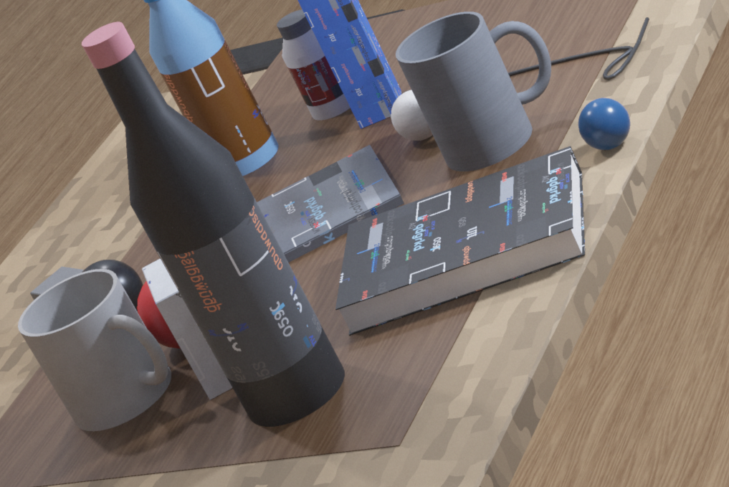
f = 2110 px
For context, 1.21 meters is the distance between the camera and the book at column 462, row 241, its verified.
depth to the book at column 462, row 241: 1.21 meters.
